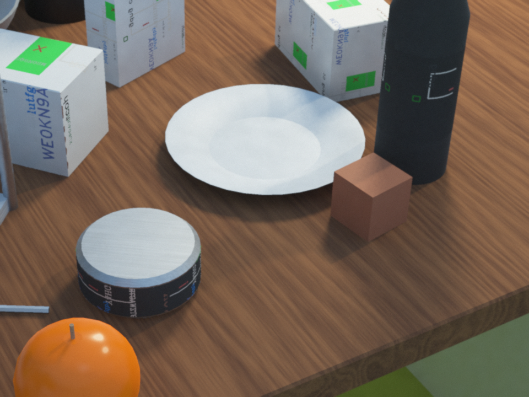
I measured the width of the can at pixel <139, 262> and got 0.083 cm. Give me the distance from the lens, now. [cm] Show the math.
0.083 cm can't be right, so I'll go by the picture.
Actual span ≈ 8.3 cm
Opposite edges: (76, 263), (200, 263)
Span in the image = 200 − 76 = 124 px
Focal length ≈ 1080 px
Distance = focal length × actual span / span in the image = 1080 × 8.3 / 124 = 72.3 cm
